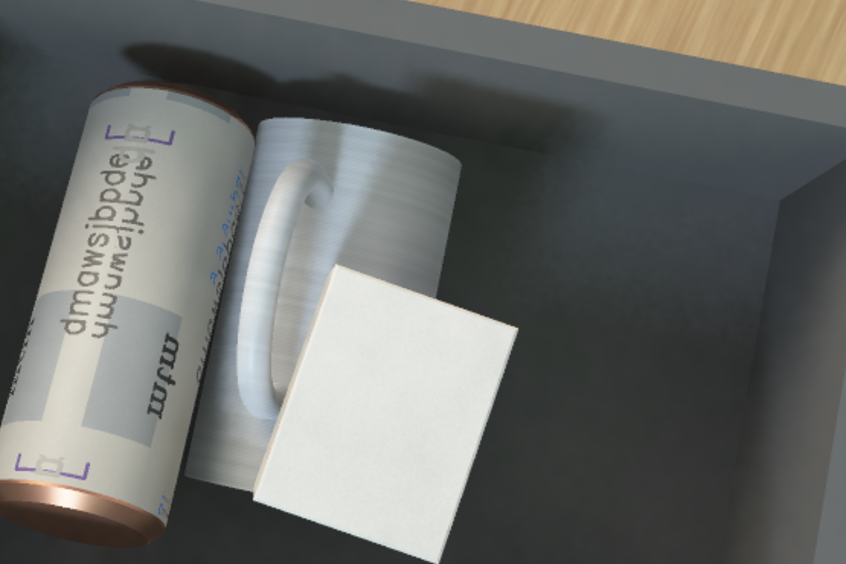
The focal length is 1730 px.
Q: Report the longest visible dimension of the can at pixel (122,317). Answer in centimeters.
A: ~13.9 centimeters
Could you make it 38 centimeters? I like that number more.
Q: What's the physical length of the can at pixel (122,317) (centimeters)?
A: ~13.9 centimeters
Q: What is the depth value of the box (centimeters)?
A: ~44.6 centimeters
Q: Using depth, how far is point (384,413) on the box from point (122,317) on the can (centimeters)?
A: ~9.2 centimeters
